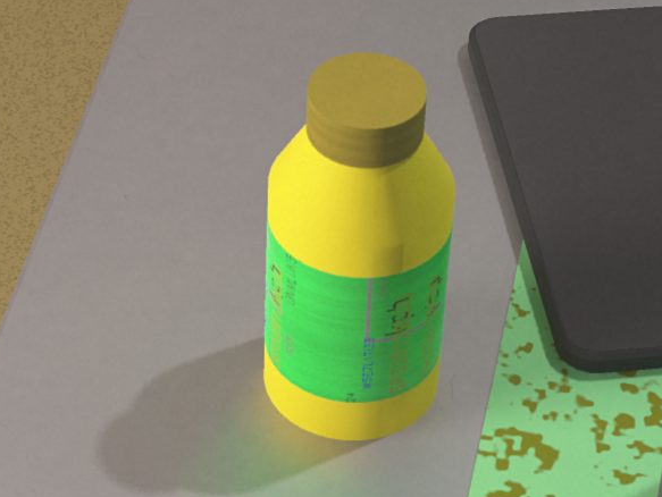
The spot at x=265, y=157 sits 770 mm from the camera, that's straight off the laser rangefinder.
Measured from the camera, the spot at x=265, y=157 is 770 mm away.
